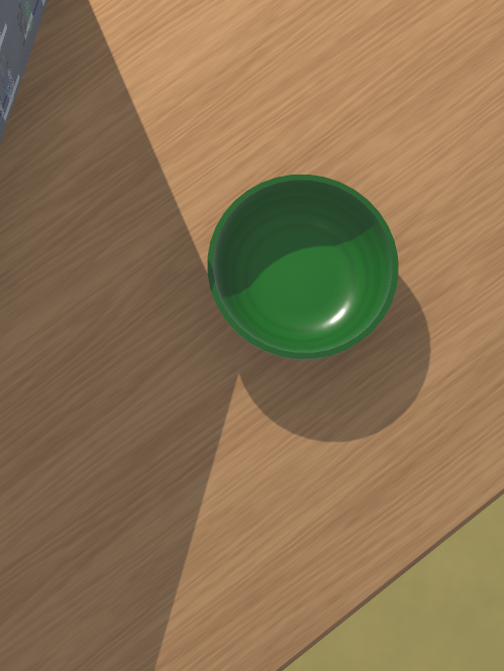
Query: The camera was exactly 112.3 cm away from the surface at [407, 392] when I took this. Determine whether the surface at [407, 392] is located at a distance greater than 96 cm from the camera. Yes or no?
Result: Yes.
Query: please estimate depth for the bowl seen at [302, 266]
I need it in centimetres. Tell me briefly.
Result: The camera is separated from the bowl seen at [302, 266] by 113.3 cm.
